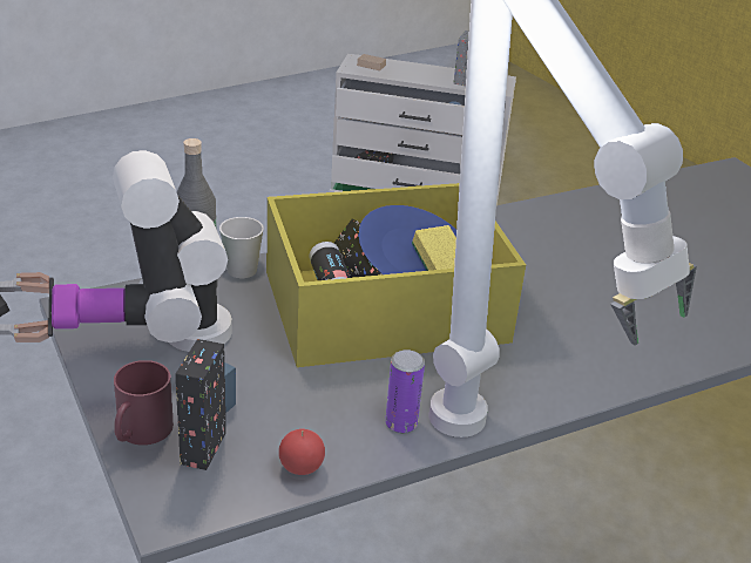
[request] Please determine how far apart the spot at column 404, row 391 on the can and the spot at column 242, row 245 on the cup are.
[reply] 0.51 m.
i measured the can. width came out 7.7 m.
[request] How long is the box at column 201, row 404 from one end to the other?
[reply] 0.2 m.
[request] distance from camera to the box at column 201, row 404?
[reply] 1.48 m.
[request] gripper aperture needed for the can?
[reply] I think there's been a mix-up: it looks like 0.05 m, not 7.7 m.
